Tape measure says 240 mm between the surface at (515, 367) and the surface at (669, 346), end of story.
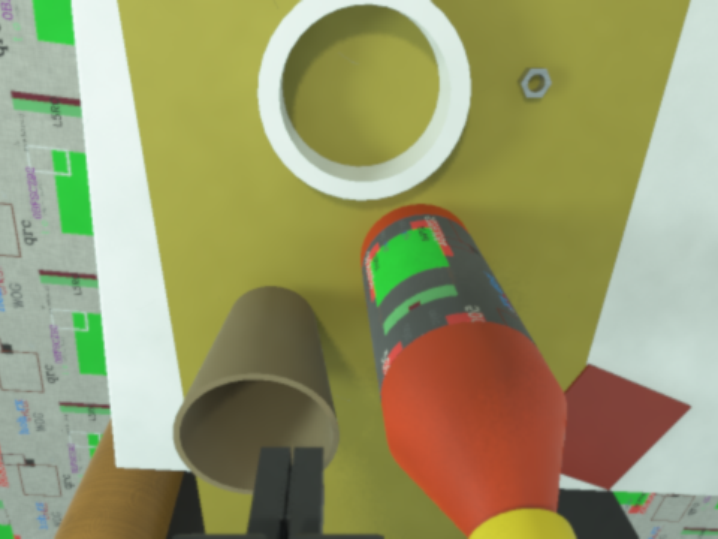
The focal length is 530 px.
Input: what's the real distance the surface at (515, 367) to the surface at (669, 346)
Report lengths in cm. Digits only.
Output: 24
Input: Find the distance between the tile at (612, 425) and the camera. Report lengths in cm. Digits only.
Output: 38.6
